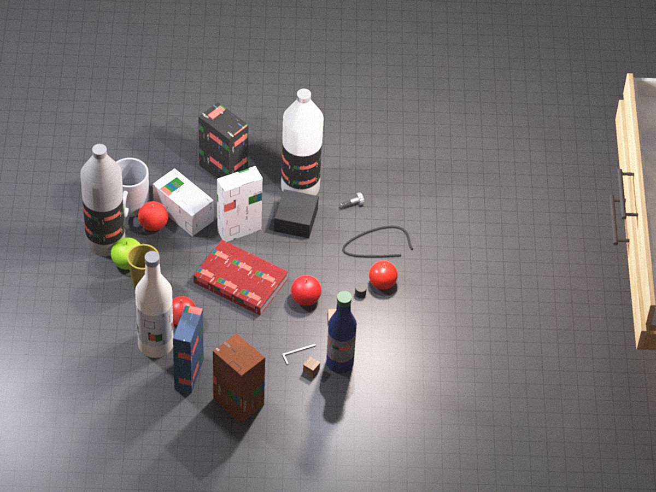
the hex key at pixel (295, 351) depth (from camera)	4.84 metres
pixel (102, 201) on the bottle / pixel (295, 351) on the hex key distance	0.53 metres
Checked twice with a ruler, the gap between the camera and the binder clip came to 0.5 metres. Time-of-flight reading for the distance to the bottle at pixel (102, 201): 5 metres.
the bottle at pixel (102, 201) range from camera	5 metres
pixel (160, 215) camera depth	5.16 metres
